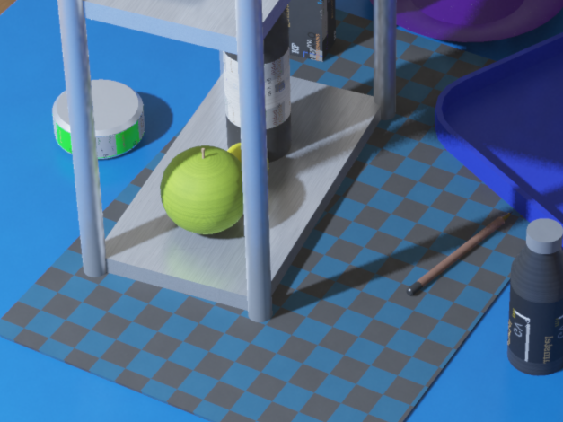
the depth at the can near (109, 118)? approx. 8 feet
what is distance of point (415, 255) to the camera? approx. 7.6 feet
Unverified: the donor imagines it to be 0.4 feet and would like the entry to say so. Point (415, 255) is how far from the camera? approx. 7.6 feet
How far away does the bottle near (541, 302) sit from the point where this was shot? approx. 7.1 feet
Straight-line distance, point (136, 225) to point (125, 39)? approx. 1 foot
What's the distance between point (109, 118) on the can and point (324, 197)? approx. 0.7 feet
